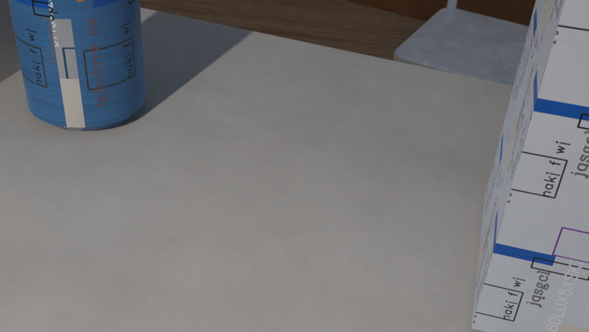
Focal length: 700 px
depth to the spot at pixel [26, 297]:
11 inches
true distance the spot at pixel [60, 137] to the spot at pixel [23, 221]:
3 inches
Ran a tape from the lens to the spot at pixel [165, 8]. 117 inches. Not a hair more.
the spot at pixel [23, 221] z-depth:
12 inches
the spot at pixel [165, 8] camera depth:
117 inches
